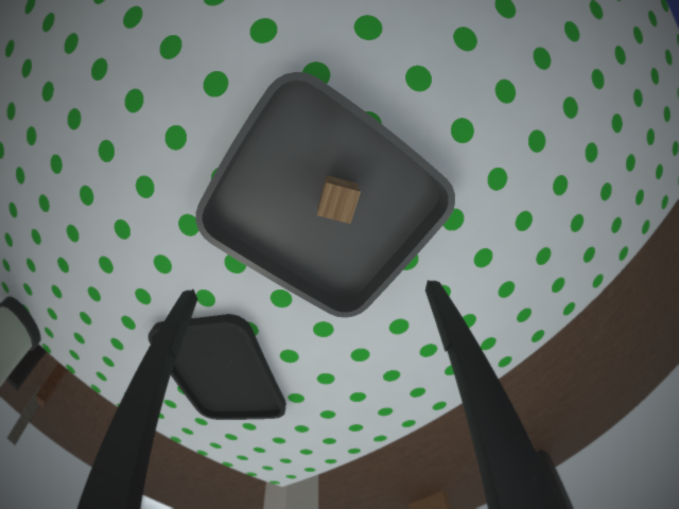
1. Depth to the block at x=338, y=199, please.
about 20.4 cm
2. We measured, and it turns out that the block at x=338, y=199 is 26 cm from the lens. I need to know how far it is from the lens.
26 cm
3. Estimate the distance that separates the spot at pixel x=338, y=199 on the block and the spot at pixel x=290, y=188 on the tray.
about 5.5 cm
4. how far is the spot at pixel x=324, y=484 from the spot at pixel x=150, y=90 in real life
about 355 cm
